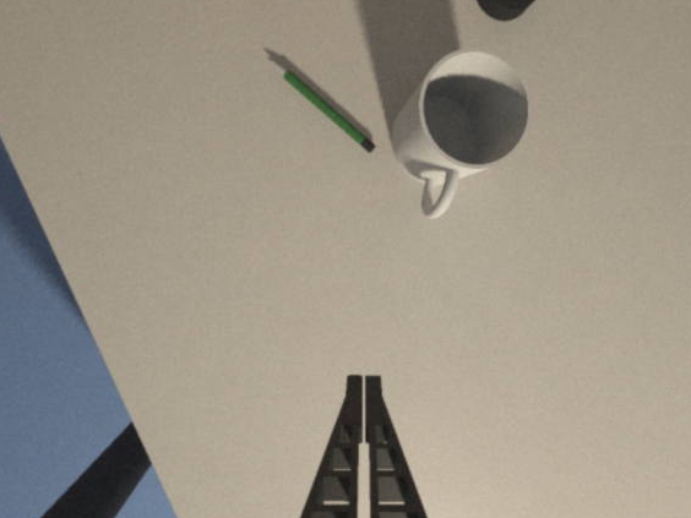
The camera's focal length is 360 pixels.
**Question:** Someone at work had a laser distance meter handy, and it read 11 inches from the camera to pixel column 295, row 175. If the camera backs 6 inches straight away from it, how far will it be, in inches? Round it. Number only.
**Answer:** 17

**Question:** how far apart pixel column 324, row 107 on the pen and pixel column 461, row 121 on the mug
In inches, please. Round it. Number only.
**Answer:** 4

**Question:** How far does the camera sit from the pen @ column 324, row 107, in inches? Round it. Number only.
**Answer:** 11

